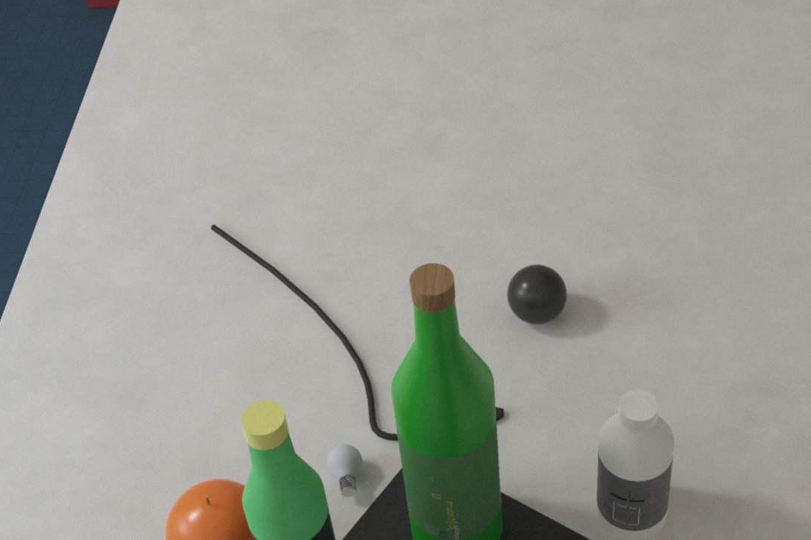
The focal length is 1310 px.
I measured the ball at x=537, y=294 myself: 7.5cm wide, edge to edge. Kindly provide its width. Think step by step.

True size = 7.5 cm (given)
Answer: 7.5 cm
